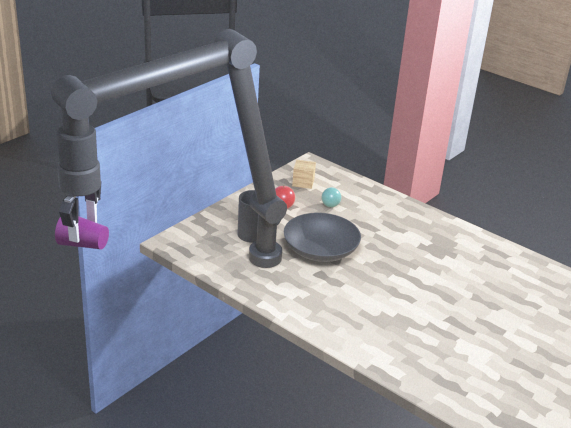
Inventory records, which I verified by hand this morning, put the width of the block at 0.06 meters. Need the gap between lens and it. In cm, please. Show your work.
Real size ≈ 6.0 cm, as given
Opposite edges: (293, 172), (314, 175)
Size in pixels = √((314 − 293)² + (175 − 172)²) = 21 px
Focal length ≈ 870 px
Depth = focal length × real size / size in pixels = 870 × 6.0 / 21 = 248.6 cm
